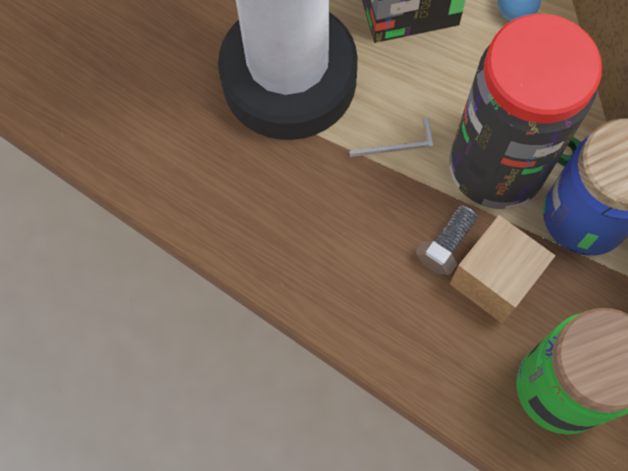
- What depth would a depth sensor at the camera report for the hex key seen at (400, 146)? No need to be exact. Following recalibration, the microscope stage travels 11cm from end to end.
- 65cm
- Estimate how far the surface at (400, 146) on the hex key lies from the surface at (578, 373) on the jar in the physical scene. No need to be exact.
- 23cm
